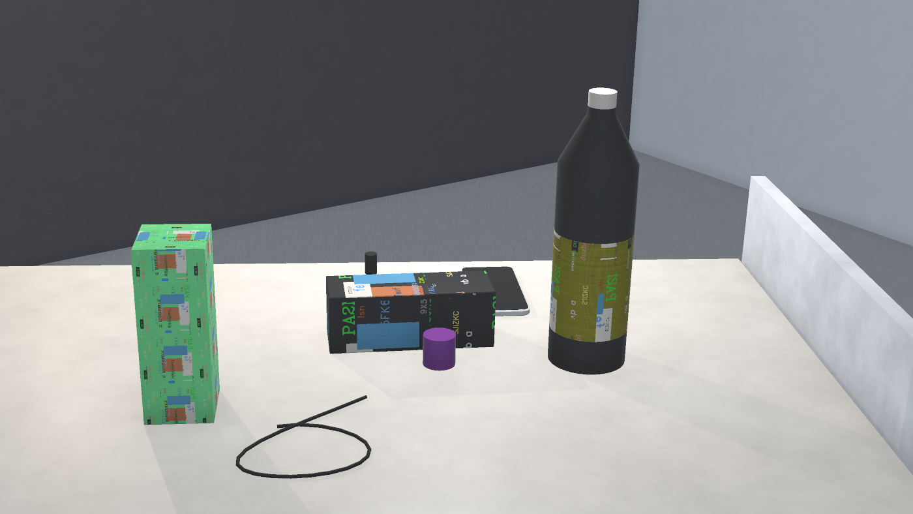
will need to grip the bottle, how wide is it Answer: about 0.09 metres
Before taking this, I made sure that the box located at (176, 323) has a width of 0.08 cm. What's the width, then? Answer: About 0.08 metres, going by the photo. Is 0.08 cm a typo?
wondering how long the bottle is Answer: about 0.32 metres
